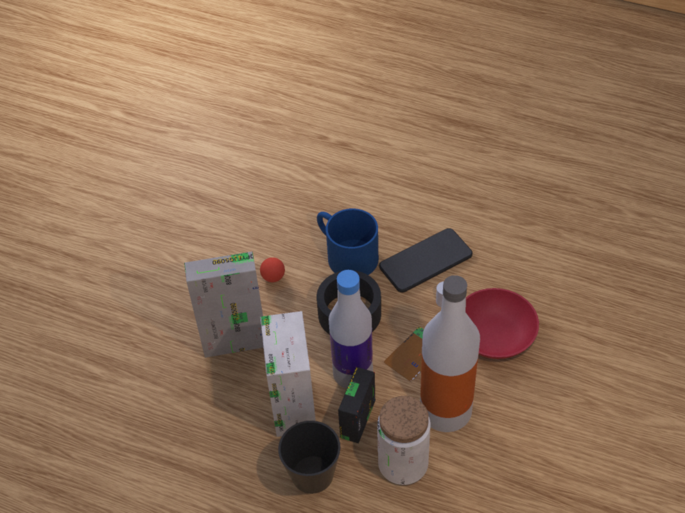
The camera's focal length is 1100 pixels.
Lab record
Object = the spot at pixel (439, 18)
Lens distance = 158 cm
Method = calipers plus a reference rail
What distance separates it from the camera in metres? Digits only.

1.58

